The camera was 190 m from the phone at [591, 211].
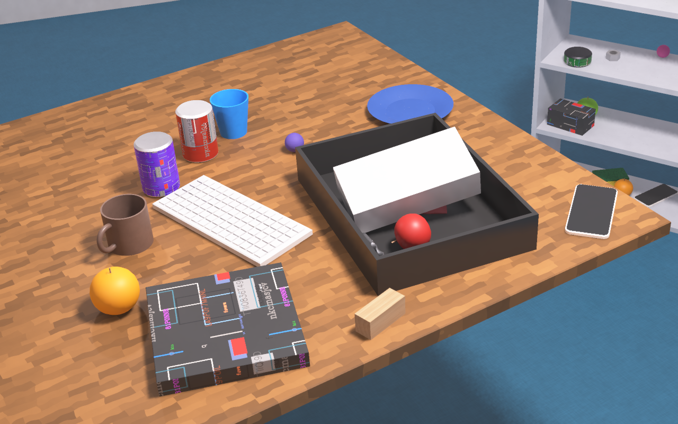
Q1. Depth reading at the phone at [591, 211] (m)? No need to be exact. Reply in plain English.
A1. That 190 m doesn't fit this picture. I'd estimate 1.8 m.

